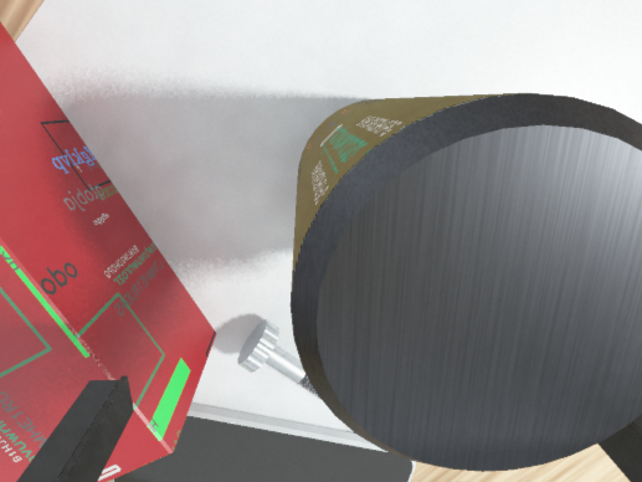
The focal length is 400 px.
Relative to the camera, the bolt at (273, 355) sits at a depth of 18.7cm.
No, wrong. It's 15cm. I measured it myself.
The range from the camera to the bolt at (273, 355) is 15cm.
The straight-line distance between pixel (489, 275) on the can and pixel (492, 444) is 2.5cm.
